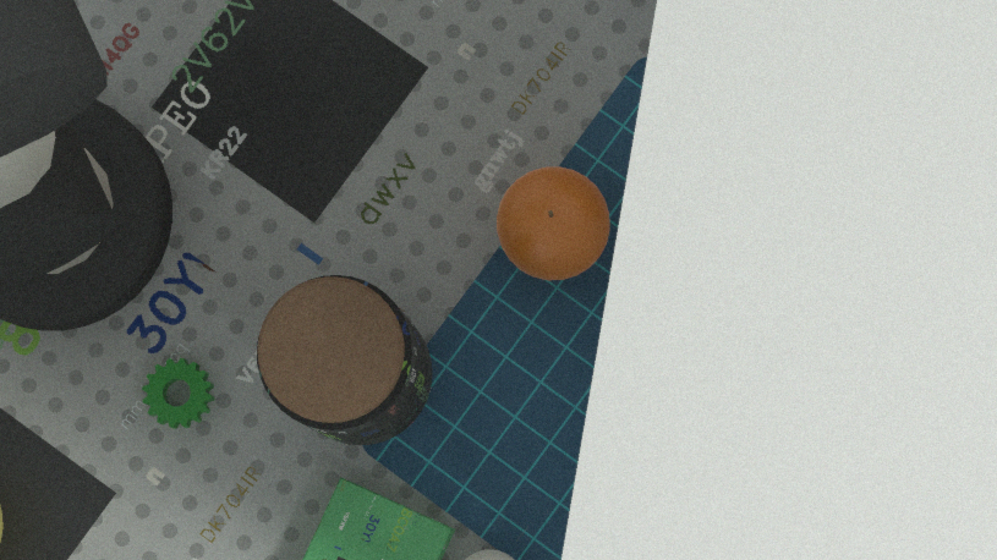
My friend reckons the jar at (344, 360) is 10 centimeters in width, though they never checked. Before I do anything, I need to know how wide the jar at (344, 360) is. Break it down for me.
Distance ≈ 130.8 cm
Opposite edges: (311, 428), (381, 289)
Size in pixels = √((381 − 311)² + (428 − 289)²) = 156 px
Focal length ≈ 2510 px
Real size = distance × size in pixels ÷ focal length = 130.8 × 156 ÷ 2510 = 8.1 cm
